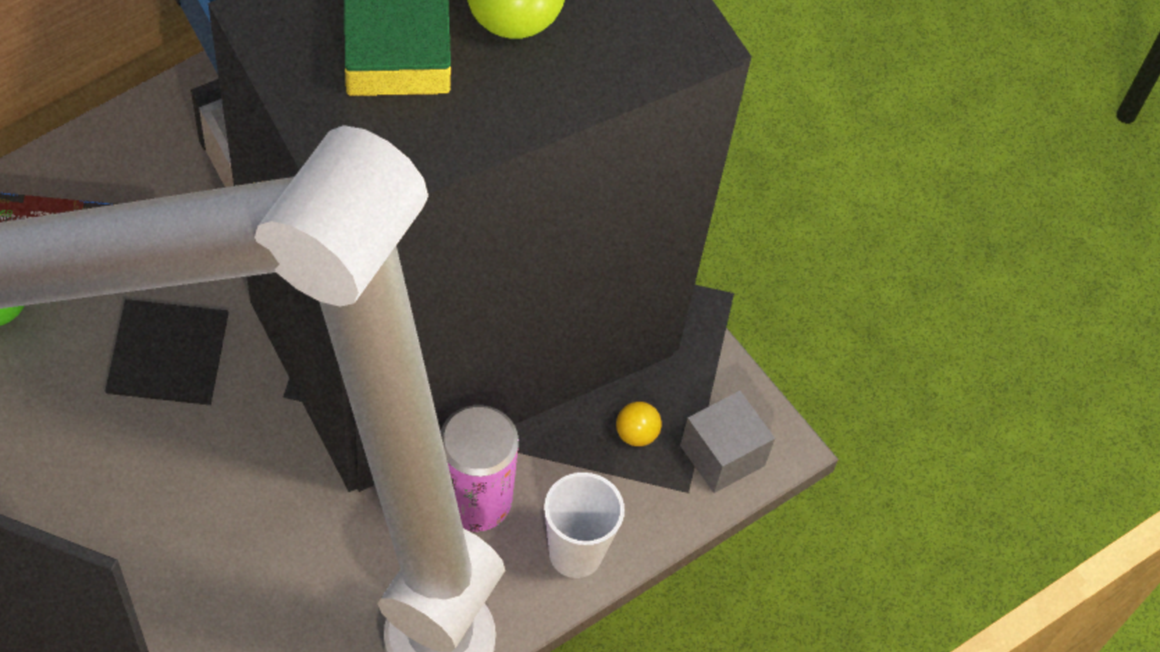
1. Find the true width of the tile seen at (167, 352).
Roughly 0.1 m
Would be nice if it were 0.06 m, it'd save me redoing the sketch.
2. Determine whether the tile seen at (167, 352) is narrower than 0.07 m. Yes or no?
No
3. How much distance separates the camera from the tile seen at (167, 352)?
Roughly 1.82 m
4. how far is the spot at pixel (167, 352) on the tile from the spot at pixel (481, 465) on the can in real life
Roughly 0.35 m
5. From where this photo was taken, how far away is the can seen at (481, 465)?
Roughly 1.64 m
